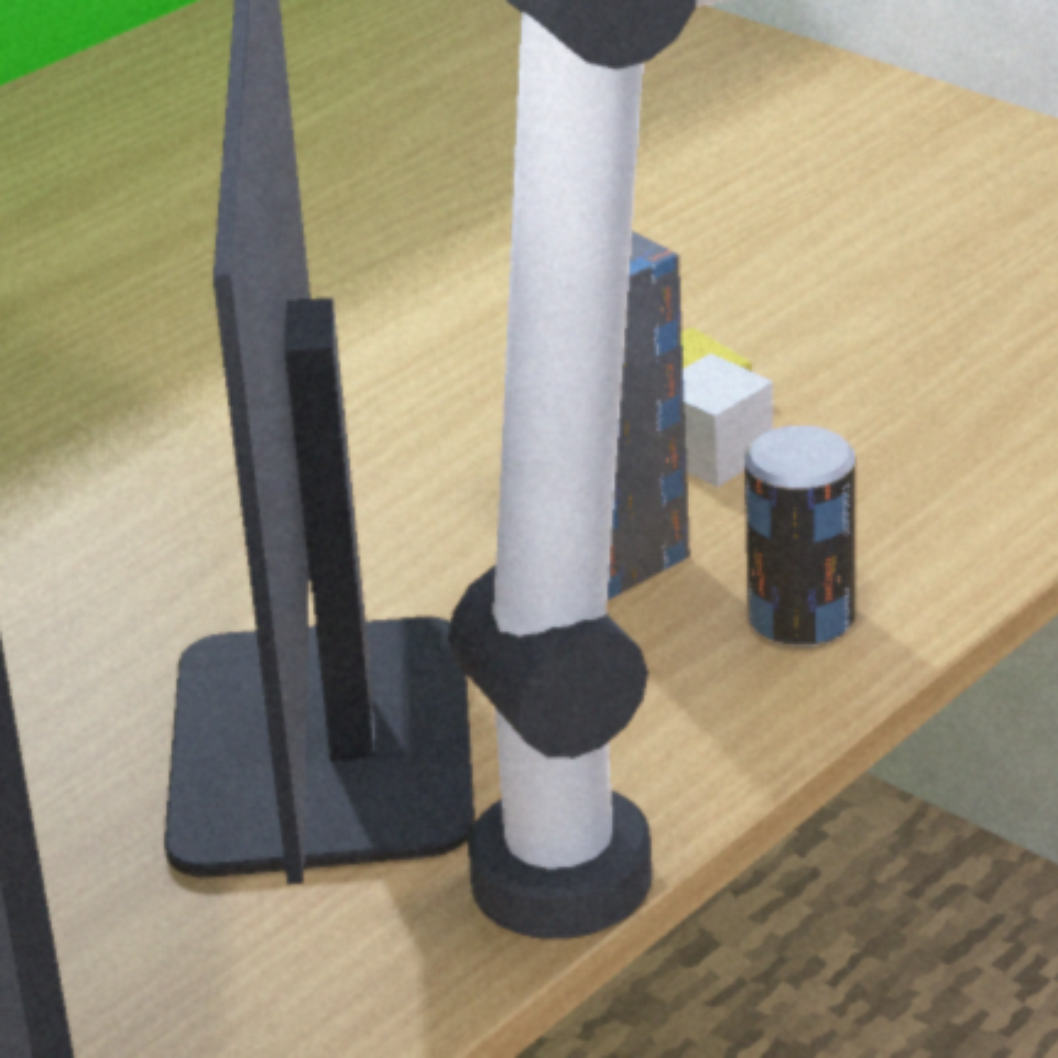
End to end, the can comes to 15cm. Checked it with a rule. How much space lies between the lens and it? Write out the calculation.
Physical span = 15.0 cm (your figure)
Endpoints: (798, 427), (802, 647)
Span in the image = sqrt((802 - 798)^2 + (647 - 427)^2) = 220 px
Focal length: about 3070 px
Distance = focal length * physical span / span in the image = 3070 * 15.0 / 220 = 209.3 cm
